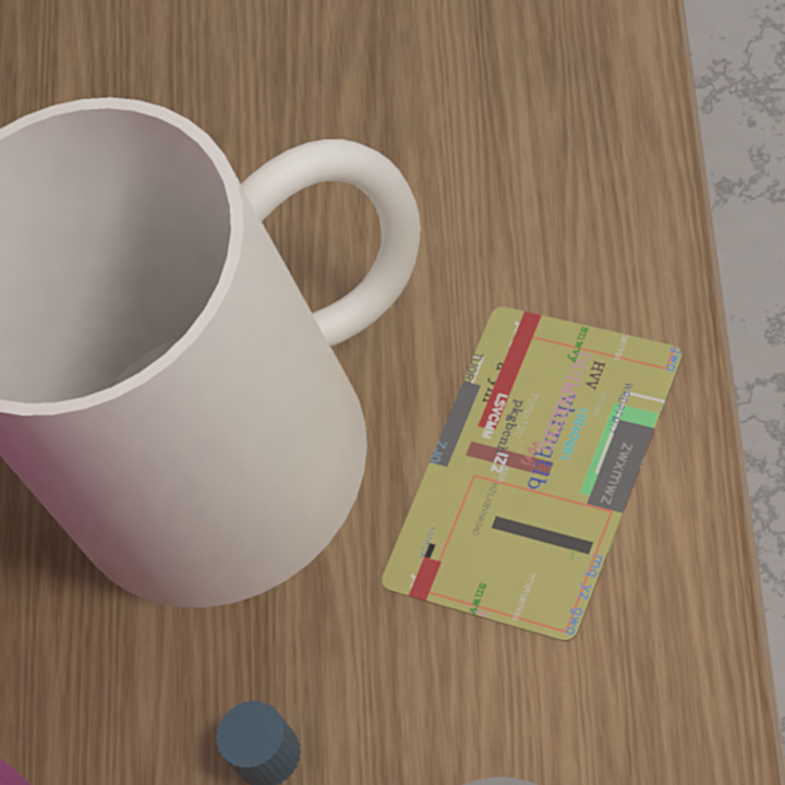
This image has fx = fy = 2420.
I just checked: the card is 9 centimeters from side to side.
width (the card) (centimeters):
9
